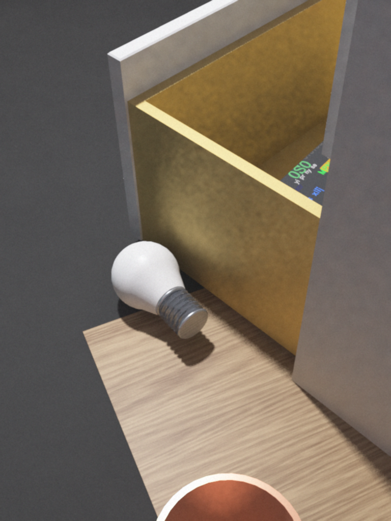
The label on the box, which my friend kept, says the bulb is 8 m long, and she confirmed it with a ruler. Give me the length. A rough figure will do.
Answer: That 8 m doesn't fit this picture. I'd estimate 8 cm.
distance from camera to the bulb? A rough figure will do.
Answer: around 44 cm
